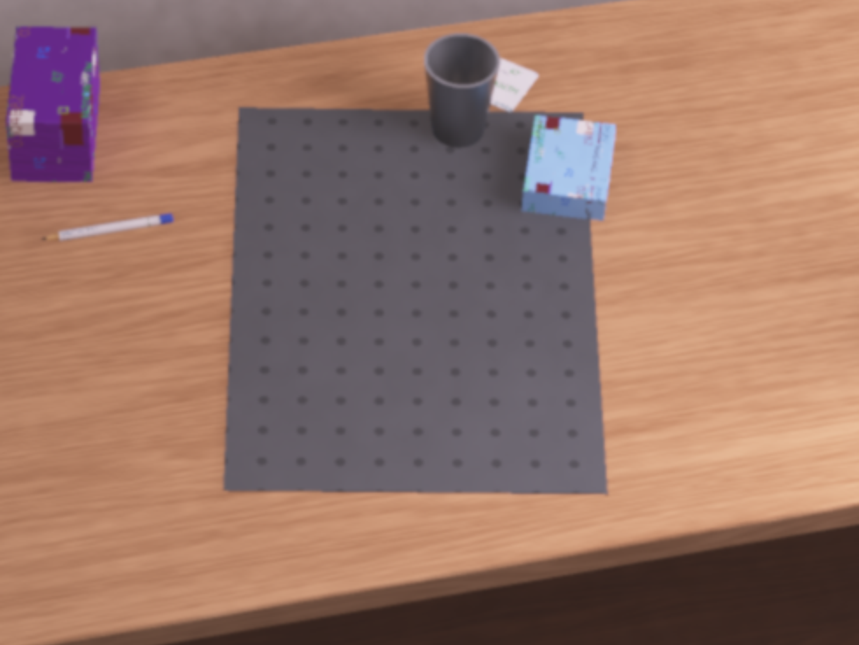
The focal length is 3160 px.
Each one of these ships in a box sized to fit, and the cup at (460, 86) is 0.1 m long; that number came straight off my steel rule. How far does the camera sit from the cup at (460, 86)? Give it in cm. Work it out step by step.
Real size = 10.0 cm (your figure)
Endpoints: (461, 34), (461, 146)
Apparent size = 146 - 34 = 112 px
Depth = focal length * real size / apparent size = 3160 * 10.0 / 112 = 282.1 cm
